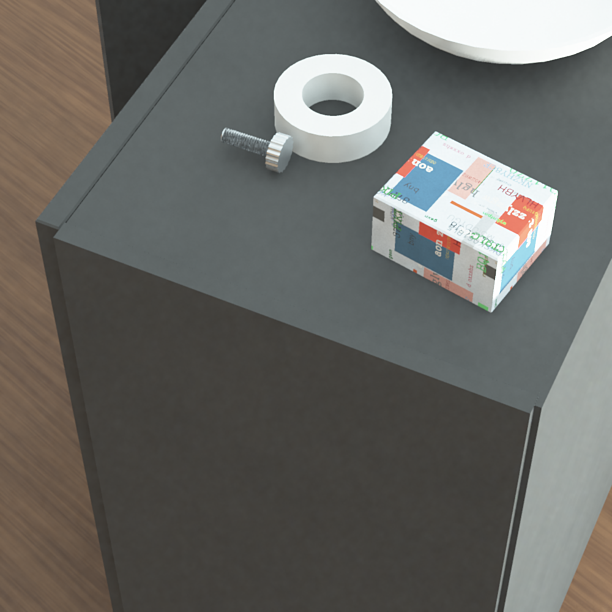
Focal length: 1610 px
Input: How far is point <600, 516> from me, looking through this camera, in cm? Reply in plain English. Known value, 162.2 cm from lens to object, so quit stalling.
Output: Point <600, 516> has a depth from the camera of 162.2 cm.
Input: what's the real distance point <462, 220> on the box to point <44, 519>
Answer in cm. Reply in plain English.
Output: The vector from point <462, 220> on the box to point <44, 519> has a length of 83.2 cm.
